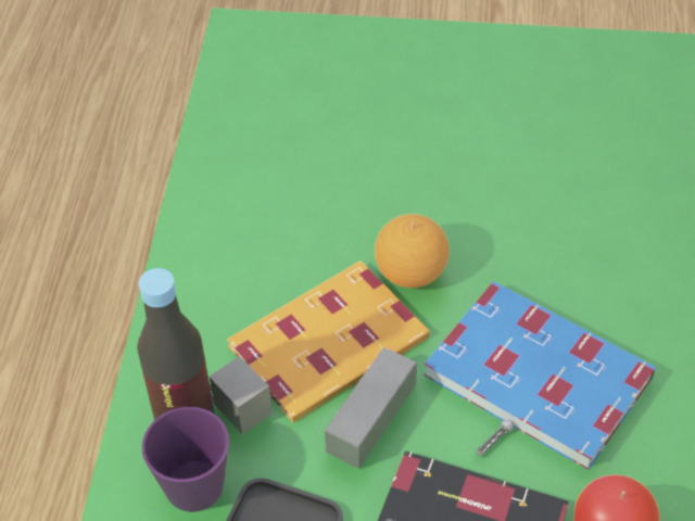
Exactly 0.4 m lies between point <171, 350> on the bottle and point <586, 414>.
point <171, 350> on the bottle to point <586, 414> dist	0.4 m
